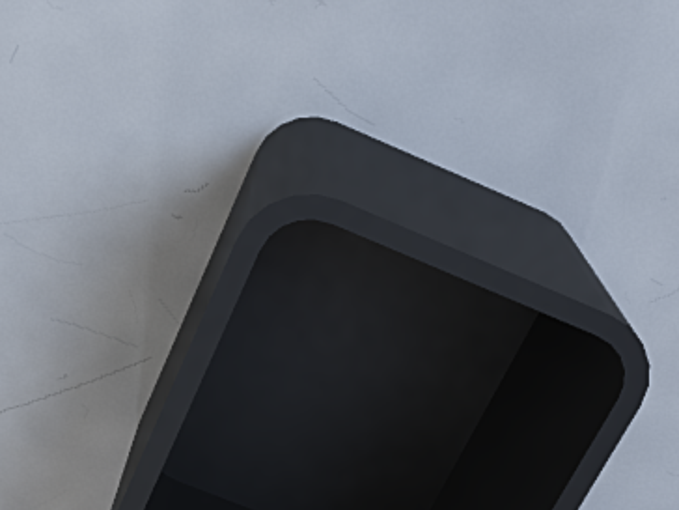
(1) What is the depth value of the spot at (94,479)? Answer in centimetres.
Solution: 28.4 cm
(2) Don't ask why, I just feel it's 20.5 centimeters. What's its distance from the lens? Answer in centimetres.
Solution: 28.4 cm
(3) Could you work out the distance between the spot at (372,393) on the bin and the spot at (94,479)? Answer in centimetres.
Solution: 7.6 cm
